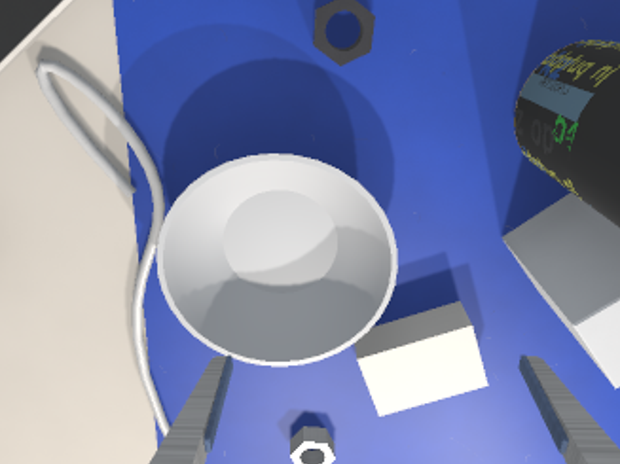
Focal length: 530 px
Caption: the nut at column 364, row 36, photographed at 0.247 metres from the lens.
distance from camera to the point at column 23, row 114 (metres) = 0.275
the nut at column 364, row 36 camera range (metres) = 0.247
